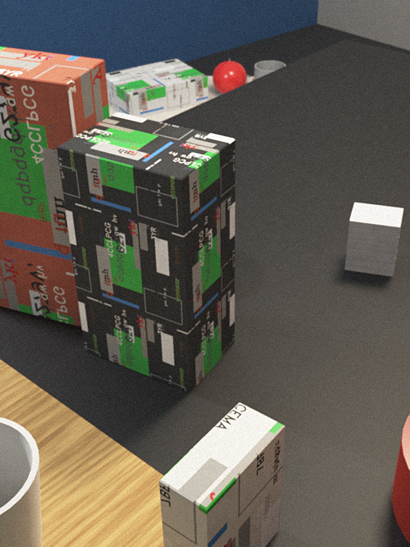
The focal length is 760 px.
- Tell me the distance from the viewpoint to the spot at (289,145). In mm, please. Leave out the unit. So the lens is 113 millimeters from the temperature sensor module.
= 881
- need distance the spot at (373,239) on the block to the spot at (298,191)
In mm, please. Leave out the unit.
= 162
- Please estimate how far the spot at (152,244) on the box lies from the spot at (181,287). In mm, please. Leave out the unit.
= 33
